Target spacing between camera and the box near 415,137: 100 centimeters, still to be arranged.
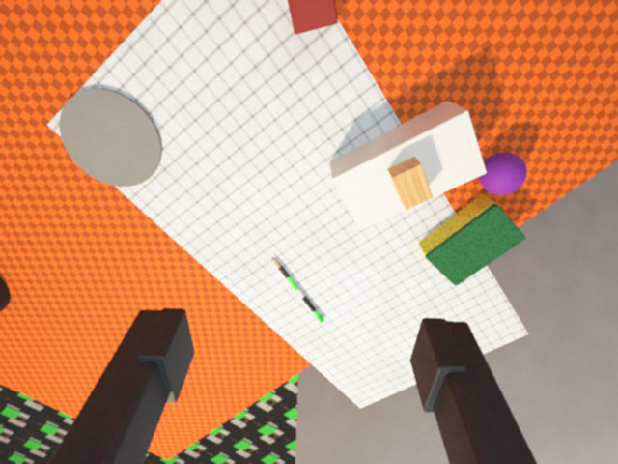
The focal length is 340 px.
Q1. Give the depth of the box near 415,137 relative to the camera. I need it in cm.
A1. 30

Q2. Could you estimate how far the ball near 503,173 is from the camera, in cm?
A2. 32.9

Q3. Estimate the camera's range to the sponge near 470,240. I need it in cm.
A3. 37.2

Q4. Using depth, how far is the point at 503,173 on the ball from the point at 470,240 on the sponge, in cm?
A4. 7.9

